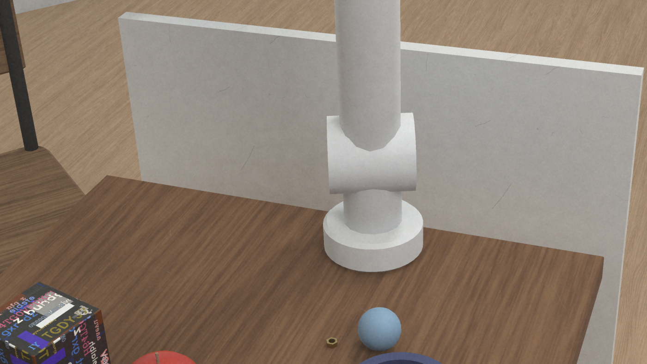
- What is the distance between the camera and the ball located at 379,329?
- 101.1 cm
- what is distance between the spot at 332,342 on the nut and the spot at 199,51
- 43.8 cm
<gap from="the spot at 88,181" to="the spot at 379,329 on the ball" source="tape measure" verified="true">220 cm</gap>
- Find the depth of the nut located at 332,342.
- 102.3 cm
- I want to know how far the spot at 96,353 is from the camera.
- 91.4 cm
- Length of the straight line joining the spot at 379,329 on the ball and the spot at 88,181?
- 220 cm
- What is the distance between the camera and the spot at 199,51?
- 129.8 cm
